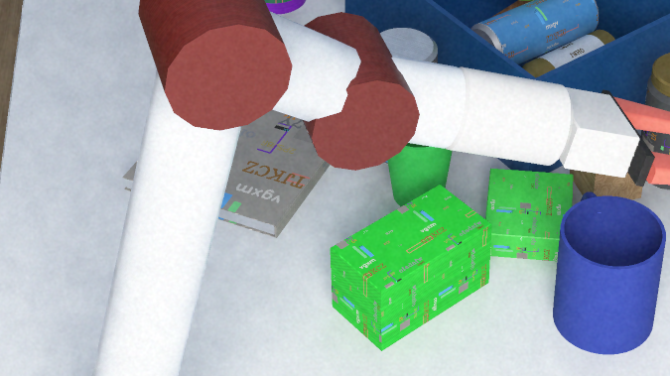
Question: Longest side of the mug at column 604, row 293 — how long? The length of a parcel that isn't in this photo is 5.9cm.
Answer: ~12.9cm

